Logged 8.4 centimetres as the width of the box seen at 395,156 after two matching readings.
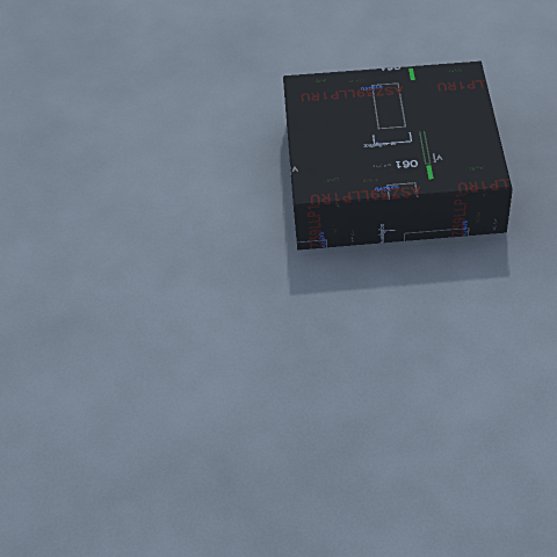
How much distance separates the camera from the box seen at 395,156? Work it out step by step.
Physical size = 8.4 cm (as stated)
Edges: (290, 162), (501, 145)
Size in the image = √((501 - 290)² + (162 - 145)²) = 212 px
Focal length ≈ 1140 px
Distance from the camera = focal length · physical size / size in the image = 1140 · 8.4 / 212 = 45.2 cm
